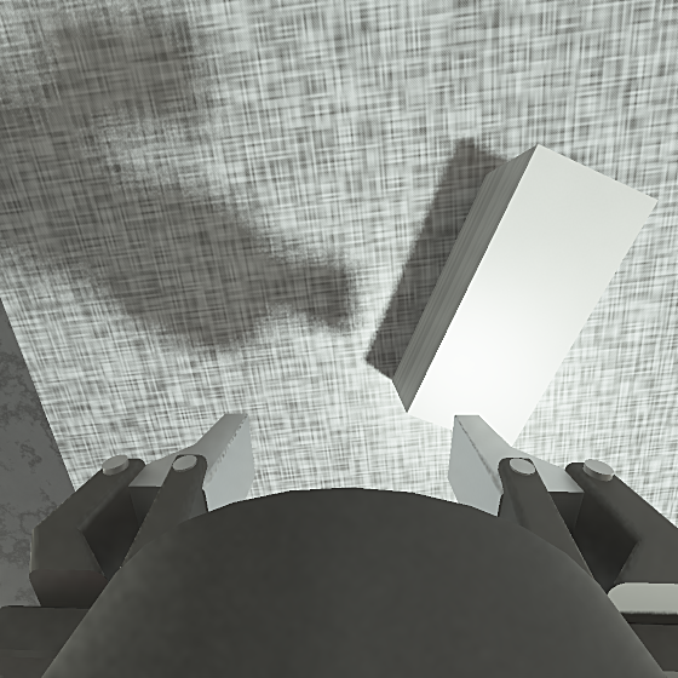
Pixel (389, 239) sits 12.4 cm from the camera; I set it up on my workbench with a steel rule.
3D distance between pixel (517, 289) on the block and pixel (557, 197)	2.8 cm
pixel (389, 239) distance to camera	12.4 cm
